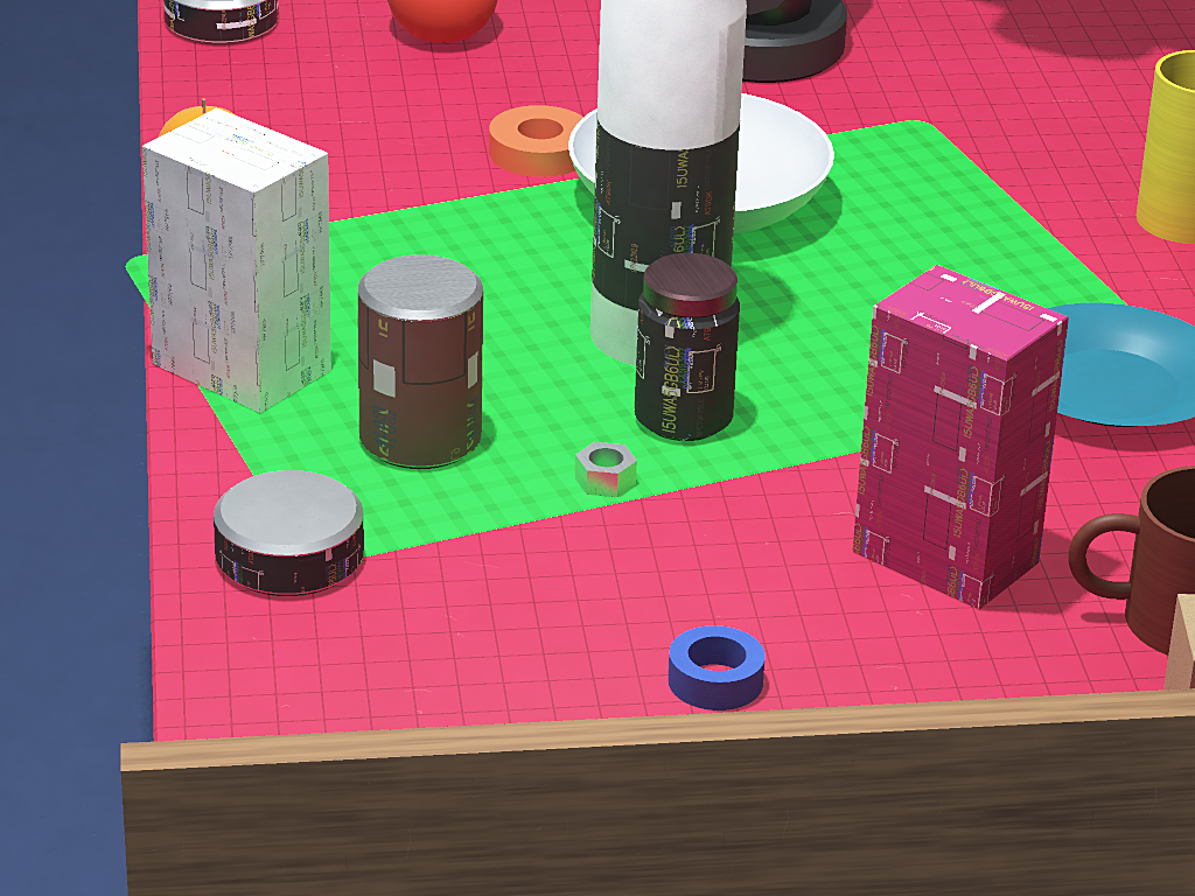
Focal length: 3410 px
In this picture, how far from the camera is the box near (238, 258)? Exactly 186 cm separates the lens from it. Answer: 186 cm
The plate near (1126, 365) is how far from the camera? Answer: 197 cm
